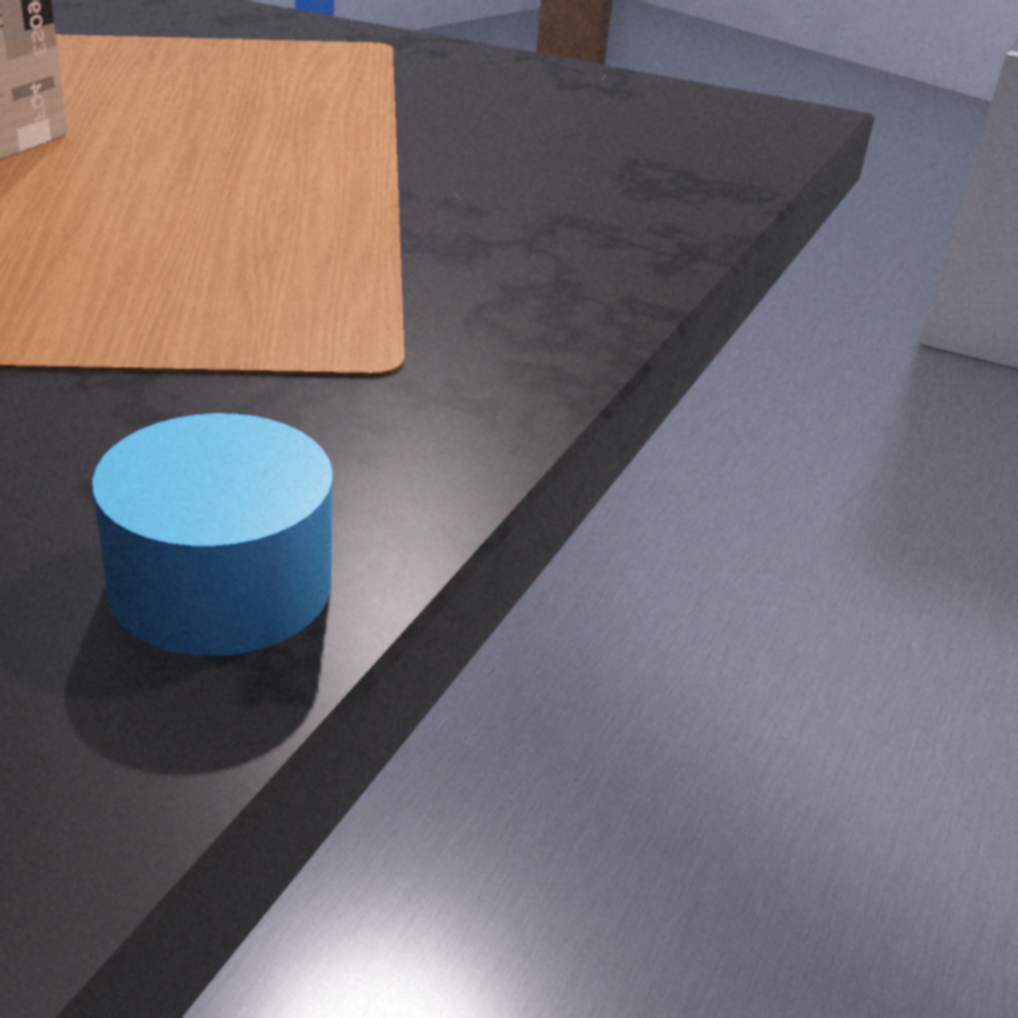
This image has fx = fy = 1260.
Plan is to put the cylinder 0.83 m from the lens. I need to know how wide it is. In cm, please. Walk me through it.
Distance from the camera ≈ 22.3 cm
Edges: (100, 534), (330, 534)
Size in pixels = 330 - 100 = 230 px
Real size = distance from the camera × size in pixels / focal length = 22.3 × 230 / 1260 = 4.1 cm
